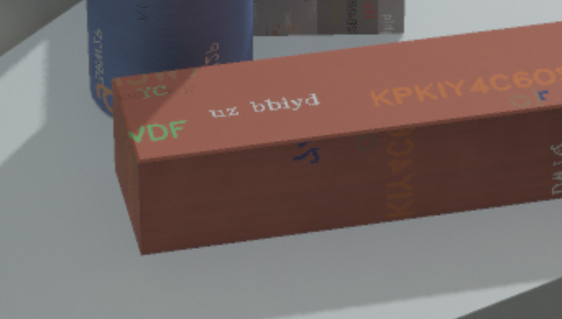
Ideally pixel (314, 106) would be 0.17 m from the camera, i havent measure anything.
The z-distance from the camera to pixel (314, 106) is 1.35 m.
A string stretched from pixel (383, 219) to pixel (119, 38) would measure 0.1 m.
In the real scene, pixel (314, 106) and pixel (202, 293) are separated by 0.07 m, point to point.
